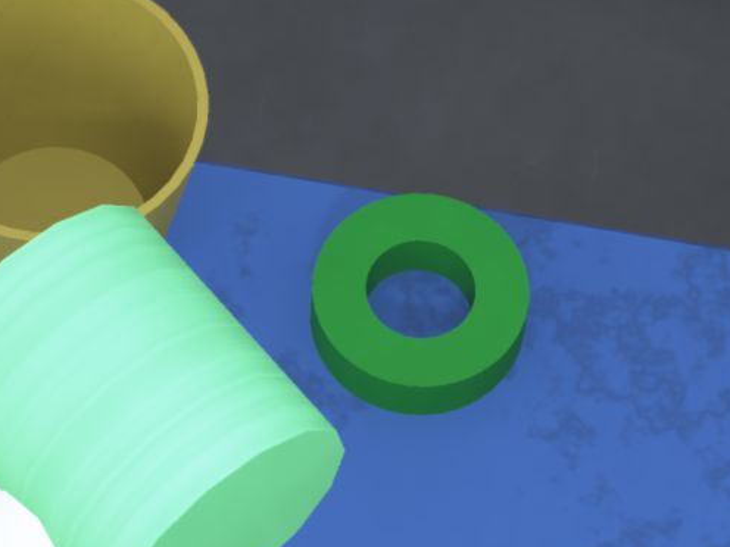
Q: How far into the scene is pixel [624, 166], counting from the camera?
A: 2.57 m.
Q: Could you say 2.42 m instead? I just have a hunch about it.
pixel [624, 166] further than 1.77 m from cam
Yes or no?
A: Yes.
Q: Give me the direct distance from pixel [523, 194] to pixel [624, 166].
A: 0.05 m.
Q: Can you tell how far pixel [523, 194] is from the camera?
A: 2.56 m.
